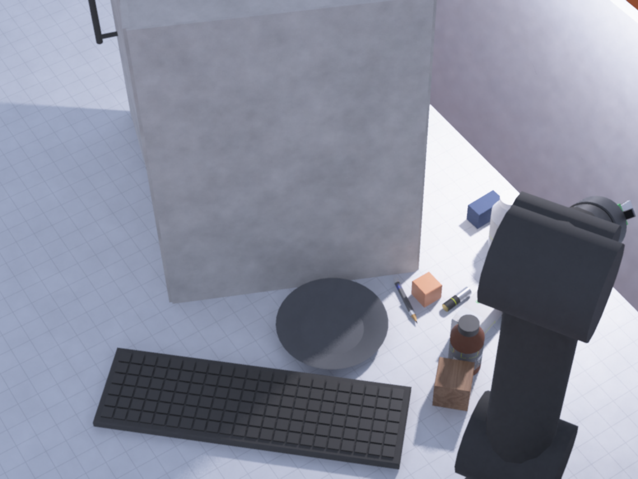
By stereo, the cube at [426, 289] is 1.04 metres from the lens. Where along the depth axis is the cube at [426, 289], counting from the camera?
1.04 metres
